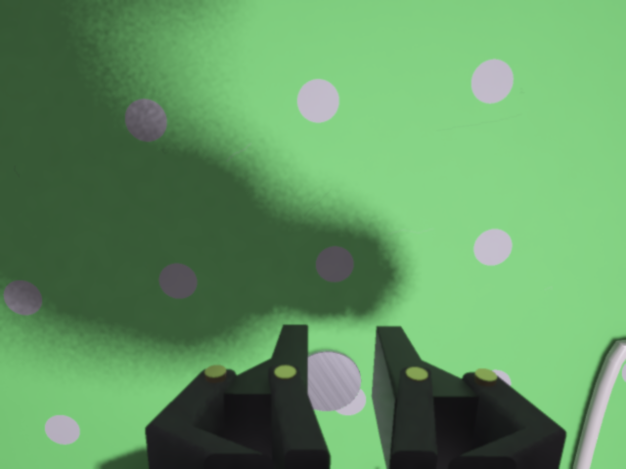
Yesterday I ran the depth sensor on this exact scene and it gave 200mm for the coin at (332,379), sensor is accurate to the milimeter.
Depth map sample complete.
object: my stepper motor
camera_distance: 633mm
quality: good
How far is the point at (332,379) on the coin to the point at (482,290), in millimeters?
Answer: 73mm
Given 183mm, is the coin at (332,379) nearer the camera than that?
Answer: no
